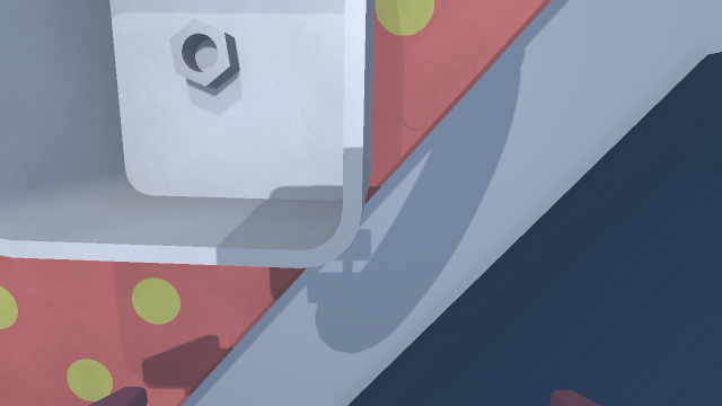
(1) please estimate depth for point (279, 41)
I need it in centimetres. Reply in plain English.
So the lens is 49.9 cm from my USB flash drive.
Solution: 14.8 cm, roughly.
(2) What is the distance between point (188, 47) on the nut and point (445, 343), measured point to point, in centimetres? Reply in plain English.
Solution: It's about 71.4 cm.
